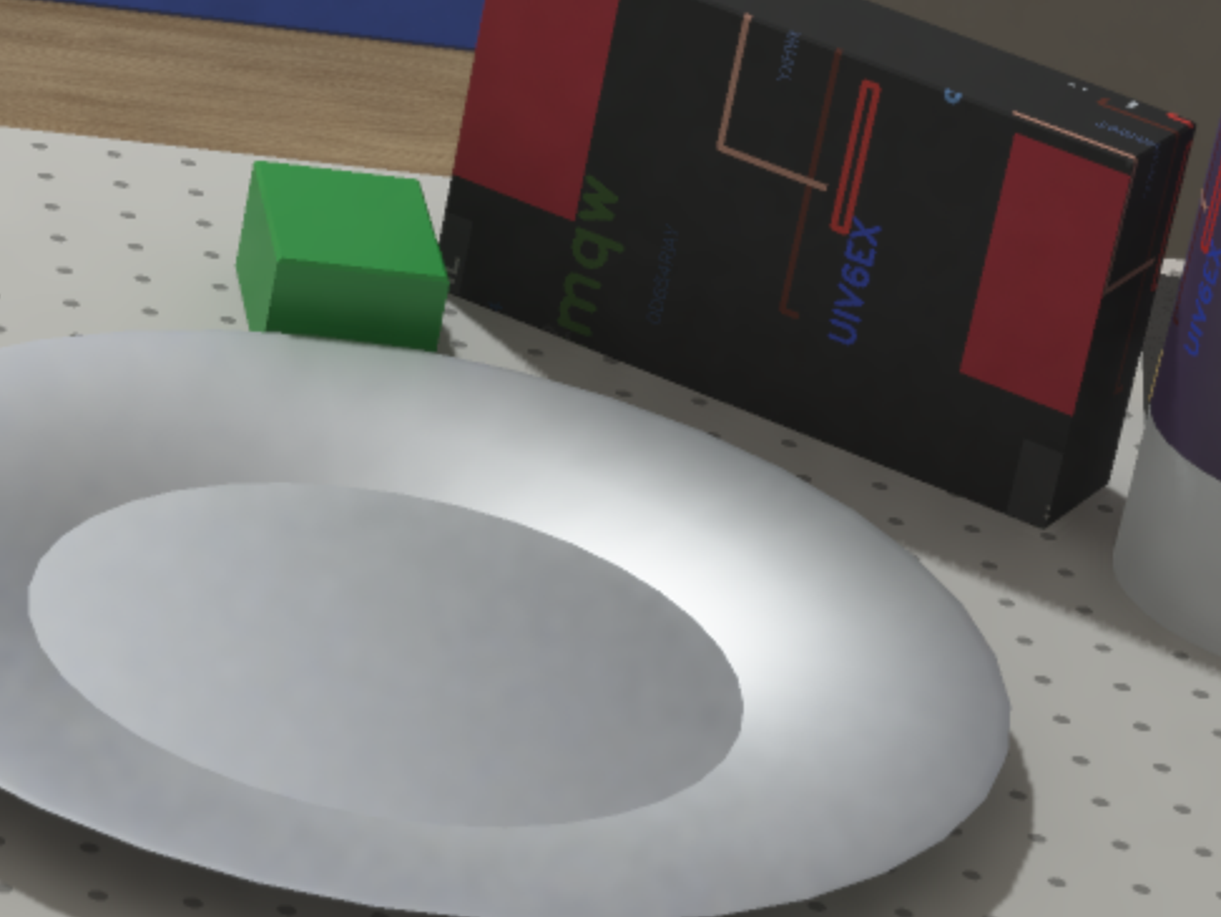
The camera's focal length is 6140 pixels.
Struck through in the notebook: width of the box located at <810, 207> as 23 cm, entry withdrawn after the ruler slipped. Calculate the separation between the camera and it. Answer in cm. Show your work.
Actual size ~ 10.1 cm
Endpoints: (730, 402), (877, 7)
Size in the image = sqrt((877 - 730)**2 + (402 - 7)**2) = 421 px
Distance from the camera = focal length * actual size / size in the image = 6140 * 10.1 / 421 = 147.3 cm
